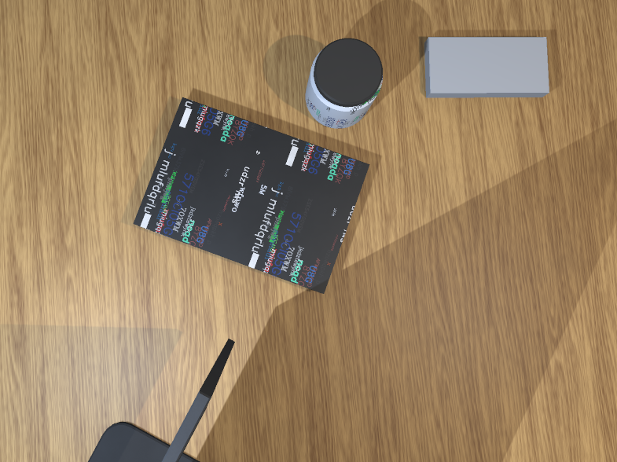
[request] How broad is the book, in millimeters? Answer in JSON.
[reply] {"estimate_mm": 168}
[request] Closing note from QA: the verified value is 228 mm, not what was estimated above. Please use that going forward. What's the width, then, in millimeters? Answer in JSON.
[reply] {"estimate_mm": 228}
